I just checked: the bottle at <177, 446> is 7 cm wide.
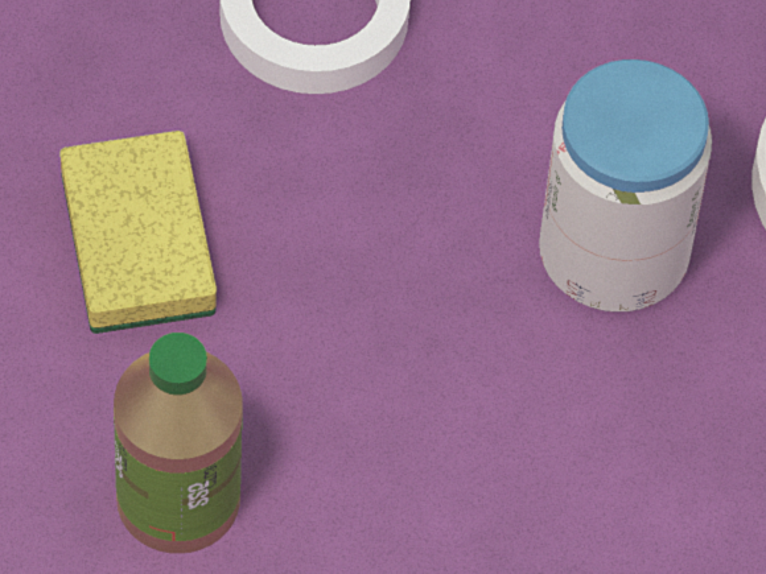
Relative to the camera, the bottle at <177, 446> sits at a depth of 230 cm.
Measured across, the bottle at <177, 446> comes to 7 cm.
